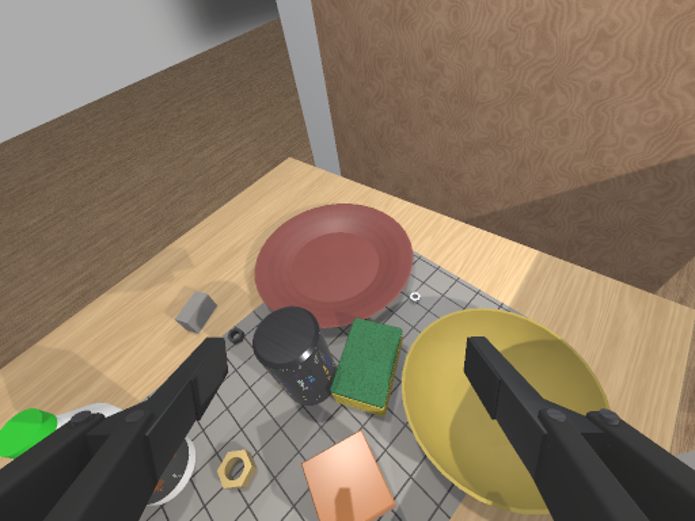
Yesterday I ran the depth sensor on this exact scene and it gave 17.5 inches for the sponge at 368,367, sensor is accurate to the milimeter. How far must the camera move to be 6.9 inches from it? 10.6 inches.
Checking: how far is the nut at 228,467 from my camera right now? ~16.7 inches.
